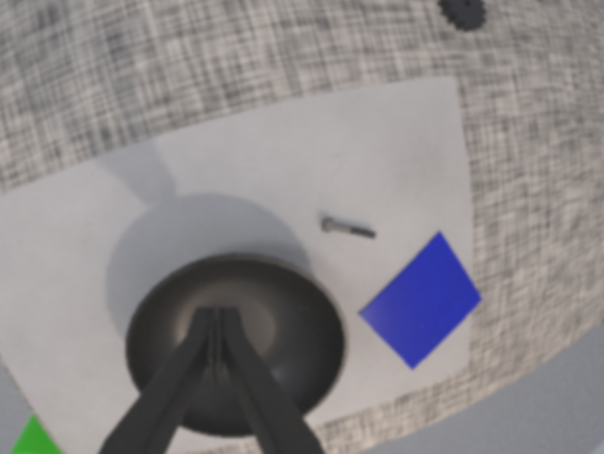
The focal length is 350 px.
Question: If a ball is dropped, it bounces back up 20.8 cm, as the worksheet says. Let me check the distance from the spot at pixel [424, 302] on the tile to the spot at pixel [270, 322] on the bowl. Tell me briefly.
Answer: My estimate is 13 cm.

